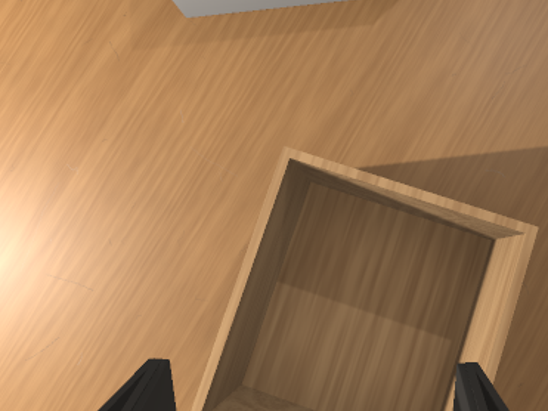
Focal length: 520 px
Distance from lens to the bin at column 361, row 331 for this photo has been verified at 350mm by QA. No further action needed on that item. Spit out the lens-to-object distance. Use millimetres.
350

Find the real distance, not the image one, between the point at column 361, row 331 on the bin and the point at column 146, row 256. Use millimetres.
161

